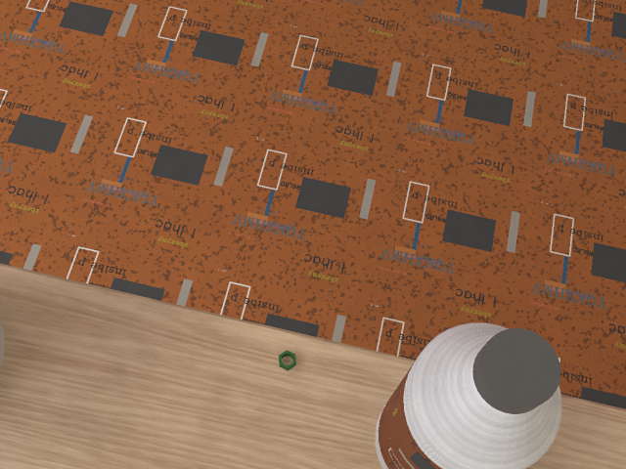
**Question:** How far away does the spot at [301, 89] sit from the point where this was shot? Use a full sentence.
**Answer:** The distance from the camera to the spot at [301, 89] is 1.407 m.

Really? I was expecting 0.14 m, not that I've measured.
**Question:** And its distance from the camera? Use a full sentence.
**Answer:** Seen from the camera, the spot at [301, 89] lies at a depth of 1.407 m.

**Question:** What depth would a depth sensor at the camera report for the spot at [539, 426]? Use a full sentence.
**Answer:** Along the camera's viewing axis, the spot at [539, 426] is 0.321 m out.

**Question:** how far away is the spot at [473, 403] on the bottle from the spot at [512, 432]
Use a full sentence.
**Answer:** In the real scene, the spot at [473, 403] on the bottle and the spot at [512, 432] are separated by 0.02 m, point to point.

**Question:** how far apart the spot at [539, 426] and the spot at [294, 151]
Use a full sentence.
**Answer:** The segment joining the spot at [539, 426] and the spot at [294, 151] has a length of 1.064 m.

